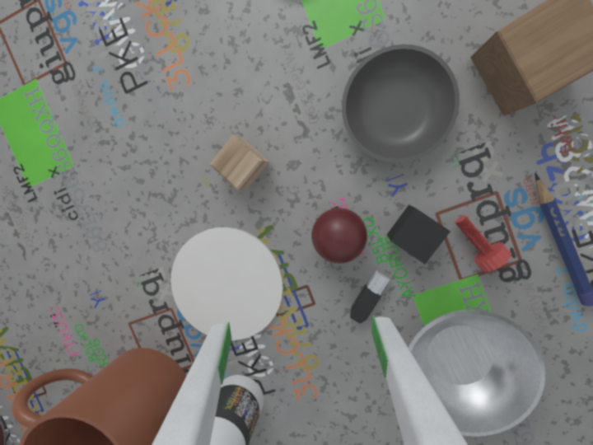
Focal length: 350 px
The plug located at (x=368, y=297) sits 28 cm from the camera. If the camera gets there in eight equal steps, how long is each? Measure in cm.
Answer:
It works out to 3.5 cm.
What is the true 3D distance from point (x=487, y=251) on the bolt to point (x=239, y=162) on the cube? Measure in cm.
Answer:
19.4 cm
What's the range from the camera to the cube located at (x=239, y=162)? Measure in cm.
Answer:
It's 26.4 cm away.
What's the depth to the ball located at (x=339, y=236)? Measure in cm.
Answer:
The depth is 24.7 cm.
